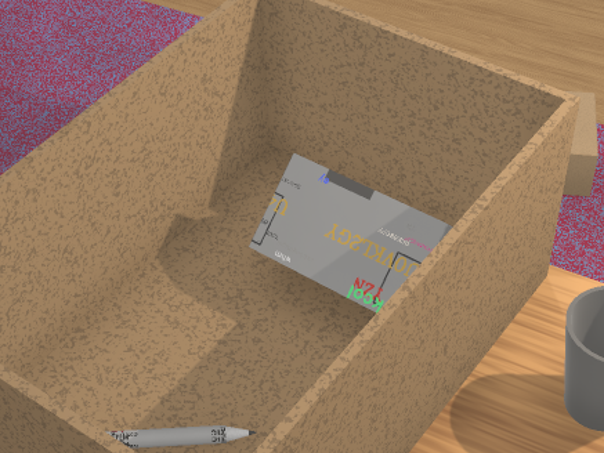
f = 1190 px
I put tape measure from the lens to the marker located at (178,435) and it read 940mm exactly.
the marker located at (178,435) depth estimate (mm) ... 940
